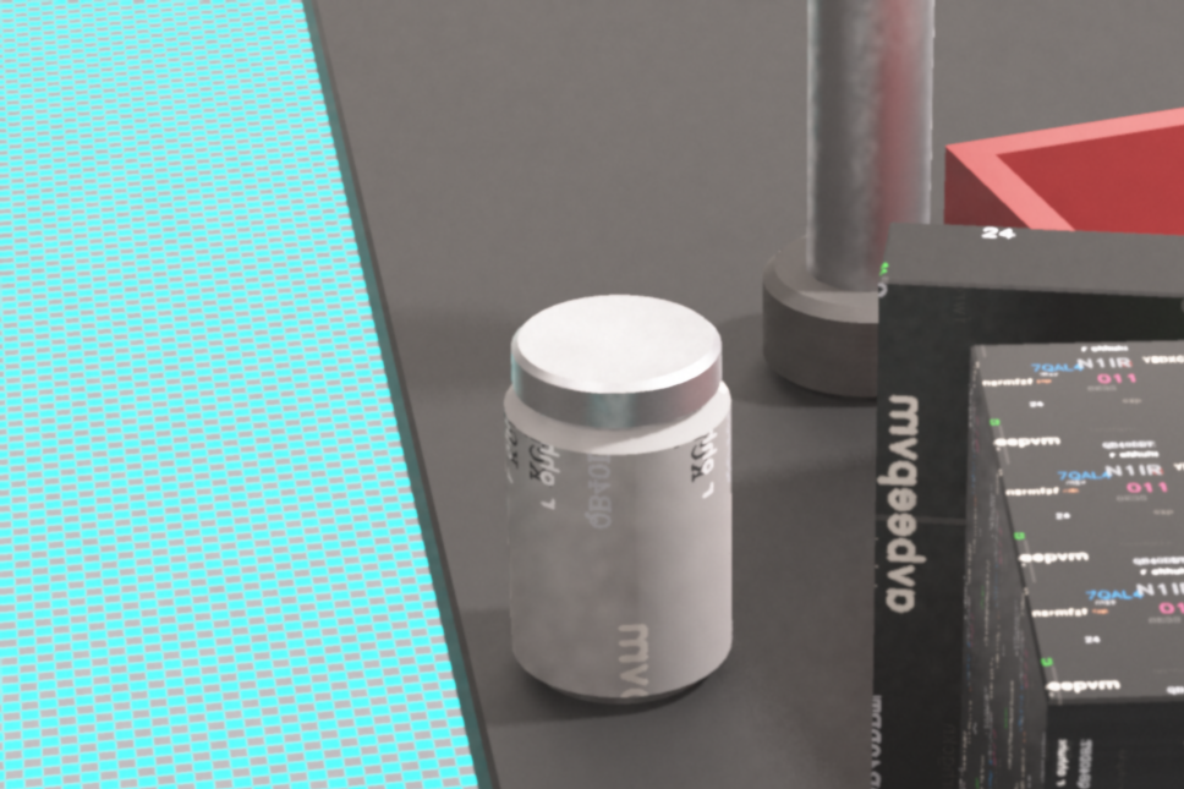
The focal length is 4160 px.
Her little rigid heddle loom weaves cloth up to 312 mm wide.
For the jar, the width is 63 mm.
